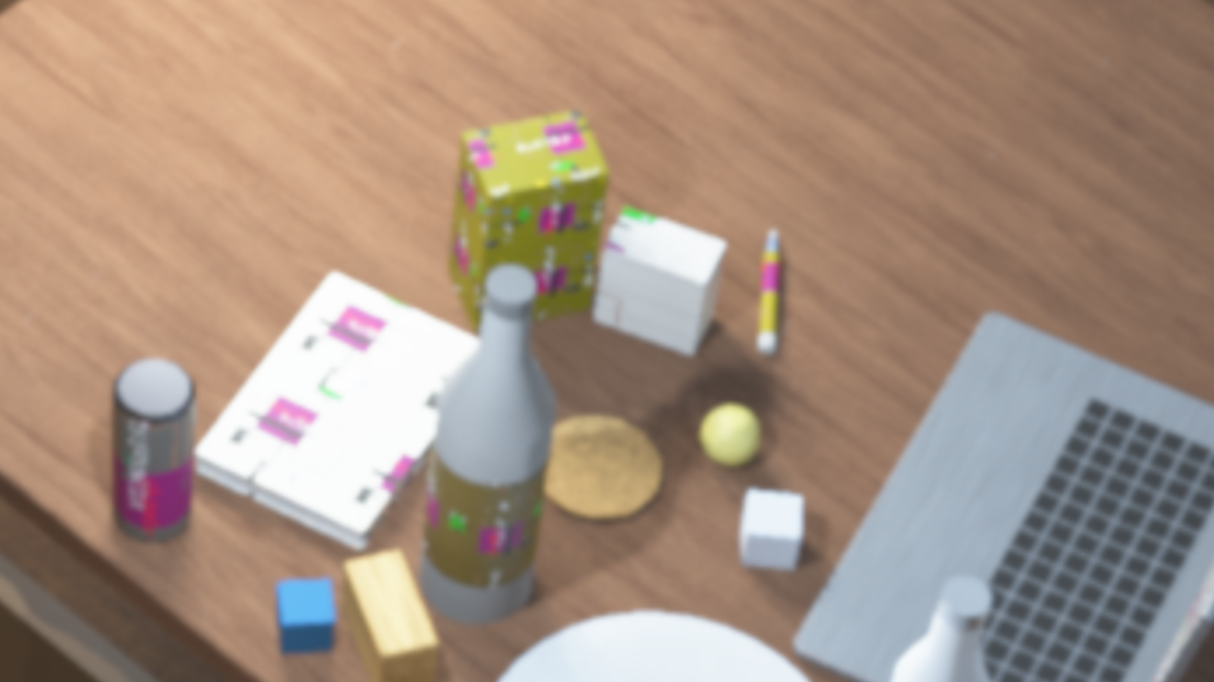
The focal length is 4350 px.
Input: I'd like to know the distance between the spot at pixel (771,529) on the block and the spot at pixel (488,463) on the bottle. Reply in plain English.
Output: approx 0.25 m
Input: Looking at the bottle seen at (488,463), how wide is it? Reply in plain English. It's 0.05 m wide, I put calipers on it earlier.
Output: 0.05 m
